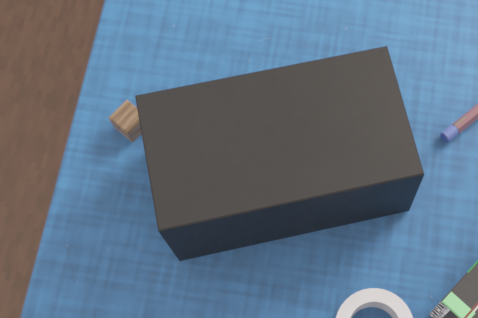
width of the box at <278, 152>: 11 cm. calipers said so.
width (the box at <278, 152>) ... 11 cm
